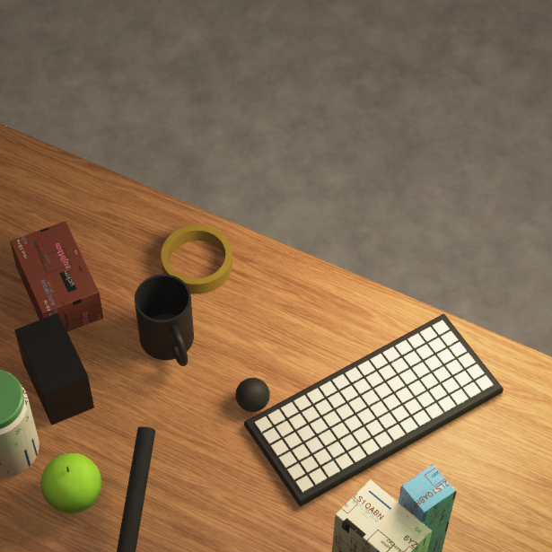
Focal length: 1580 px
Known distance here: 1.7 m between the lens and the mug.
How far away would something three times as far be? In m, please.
5.1 m.

